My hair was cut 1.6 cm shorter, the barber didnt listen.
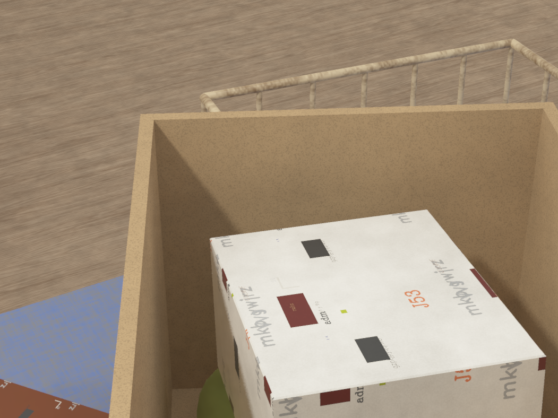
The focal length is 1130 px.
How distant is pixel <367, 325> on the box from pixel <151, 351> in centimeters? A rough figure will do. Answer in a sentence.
The vector from pixel <367, 325> on the box to pixel <151, 351> has a length of 12 cm.
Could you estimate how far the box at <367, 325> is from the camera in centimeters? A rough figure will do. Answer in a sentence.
The camera sees the box at <367, 325> at a depth of 58 cm.
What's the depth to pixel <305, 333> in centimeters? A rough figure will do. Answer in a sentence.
Seen from the camera, pixel <305, 333> lies at a depth of 58 cm.
